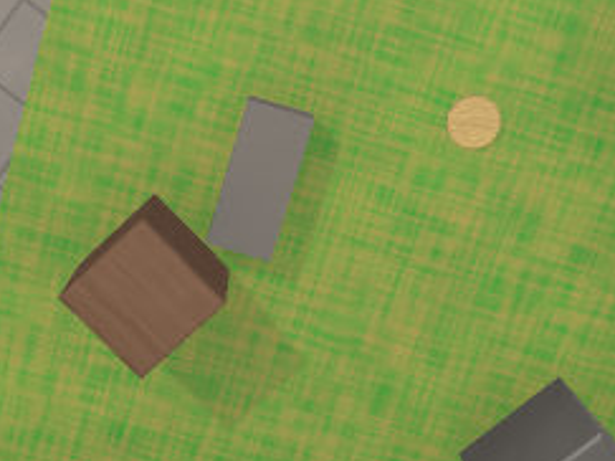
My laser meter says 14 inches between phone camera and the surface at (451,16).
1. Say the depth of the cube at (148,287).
13.1 inches from the camera.
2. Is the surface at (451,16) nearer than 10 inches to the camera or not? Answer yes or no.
no
